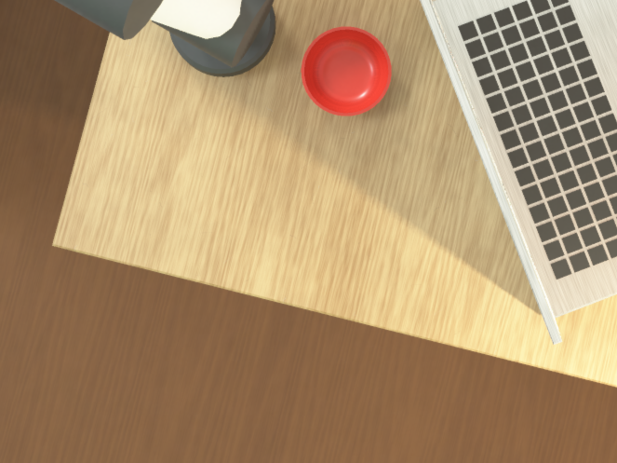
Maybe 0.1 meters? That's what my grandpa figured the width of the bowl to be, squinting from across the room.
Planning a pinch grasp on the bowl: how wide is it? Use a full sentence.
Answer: The true width of the bowl is 0.09 meters.
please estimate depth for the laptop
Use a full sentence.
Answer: Measured from the camera, the laptop is 1.37 meters away.
